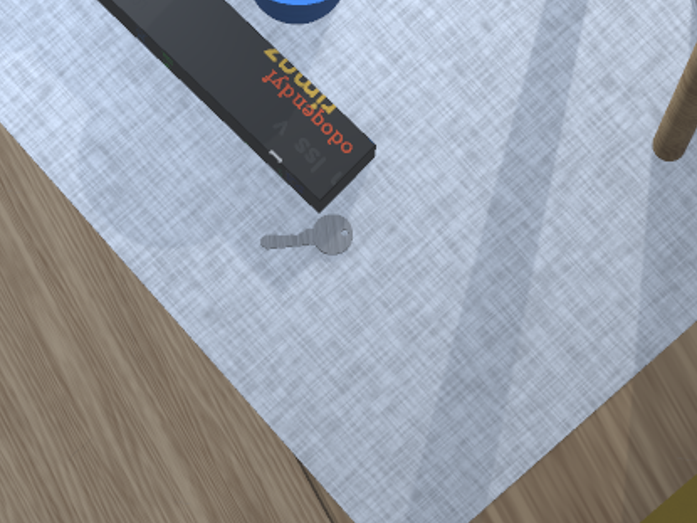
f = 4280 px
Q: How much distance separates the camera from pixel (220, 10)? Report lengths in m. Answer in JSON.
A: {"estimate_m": 2.4}
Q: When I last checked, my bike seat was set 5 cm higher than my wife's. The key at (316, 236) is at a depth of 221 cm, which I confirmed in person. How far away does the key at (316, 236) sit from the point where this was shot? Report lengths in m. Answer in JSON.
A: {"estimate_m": 2.21}
